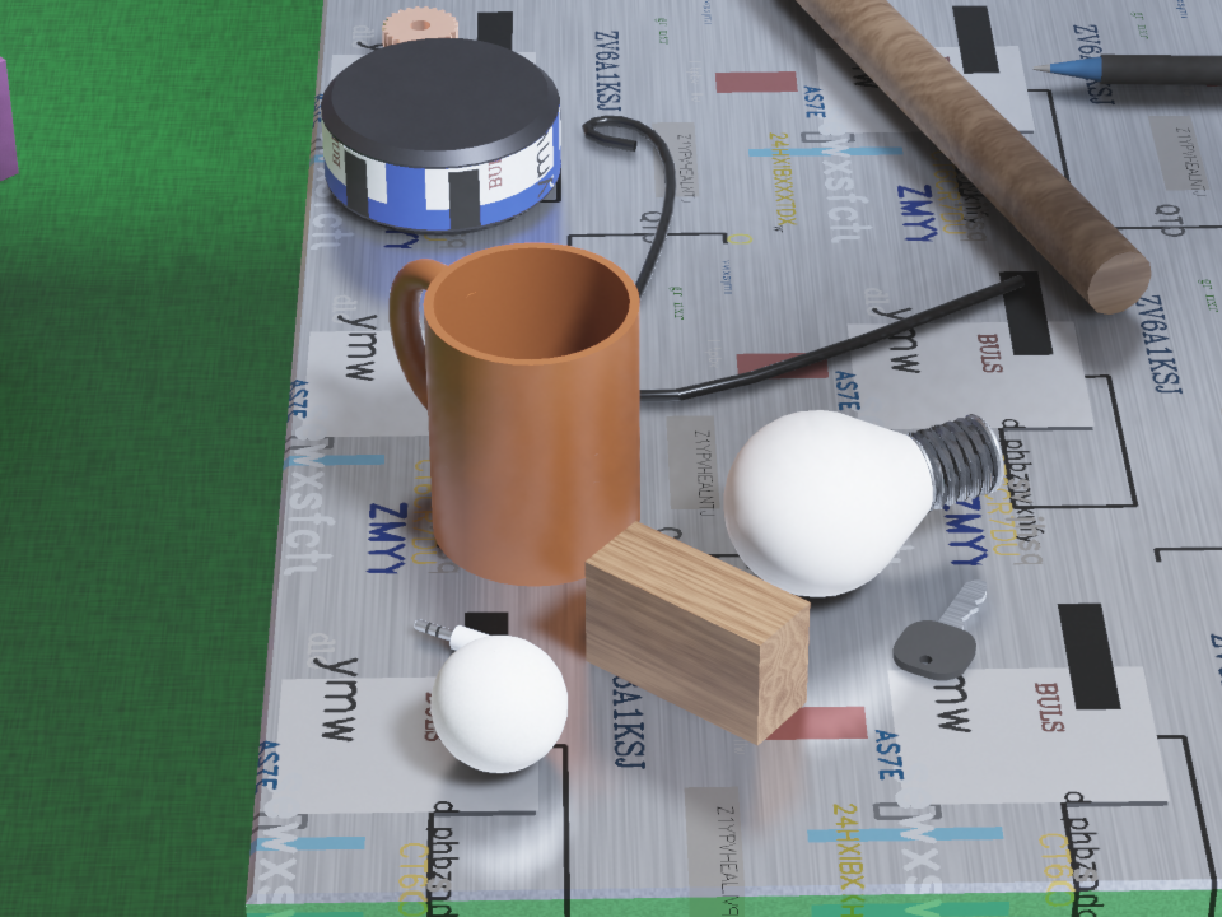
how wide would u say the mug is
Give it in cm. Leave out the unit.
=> 7
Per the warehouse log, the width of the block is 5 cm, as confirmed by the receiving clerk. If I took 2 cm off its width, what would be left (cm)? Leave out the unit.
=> 3
